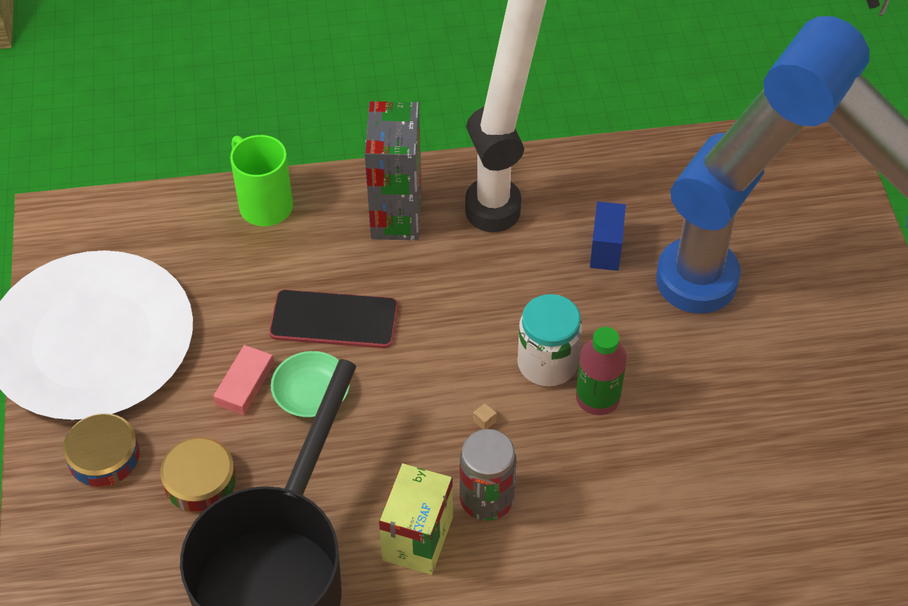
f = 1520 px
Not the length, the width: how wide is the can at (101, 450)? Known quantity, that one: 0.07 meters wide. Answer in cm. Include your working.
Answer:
Physical size = 7.0 cm (your figure)
Answer: 7.0 cm
